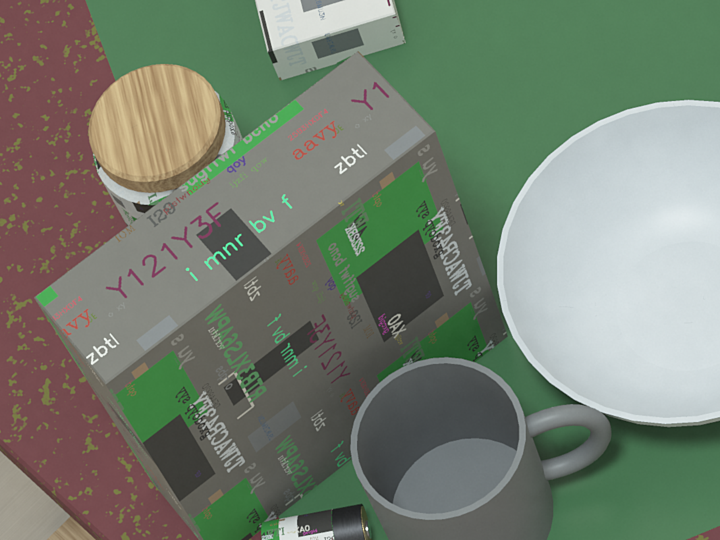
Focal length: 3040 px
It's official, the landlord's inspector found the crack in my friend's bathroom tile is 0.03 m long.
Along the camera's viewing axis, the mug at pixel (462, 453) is 1.5 m out.
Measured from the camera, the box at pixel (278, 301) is 1.36 m away.
